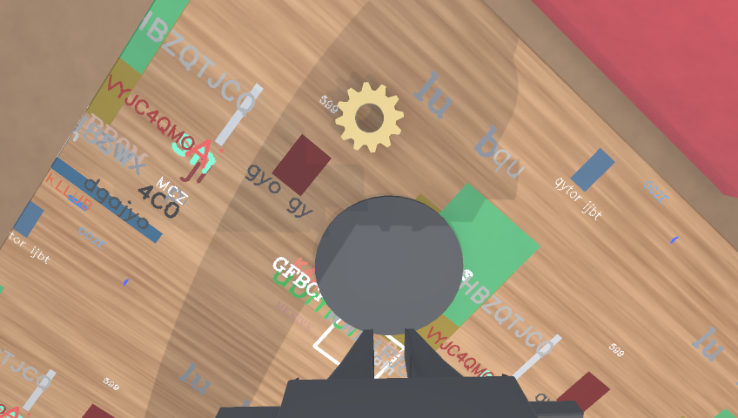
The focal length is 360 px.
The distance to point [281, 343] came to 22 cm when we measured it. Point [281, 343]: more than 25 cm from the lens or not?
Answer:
nope
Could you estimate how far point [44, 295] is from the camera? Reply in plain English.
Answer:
That's 21 cm.
